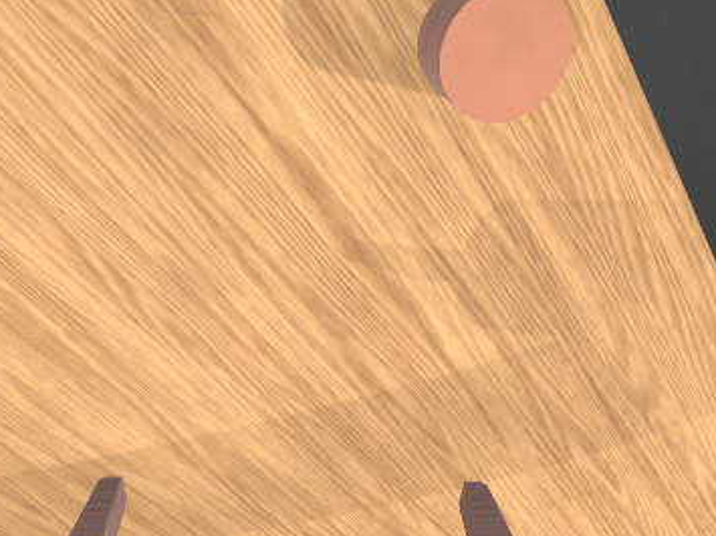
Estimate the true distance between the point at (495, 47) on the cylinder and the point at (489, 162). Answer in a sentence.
My estimate is 6cm.

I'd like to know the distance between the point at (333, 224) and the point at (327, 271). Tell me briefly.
2.1cm

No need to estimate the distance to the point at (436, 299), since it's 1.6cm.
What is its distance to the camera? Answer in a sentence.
It looks closer to 26.9cm, so I'd double-check that 1.6cm.

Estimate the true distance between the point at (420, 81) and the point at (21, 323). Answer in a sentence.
I get 19.8cm.

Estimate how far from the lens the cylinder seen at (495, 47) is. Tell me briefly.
Around 19cm.

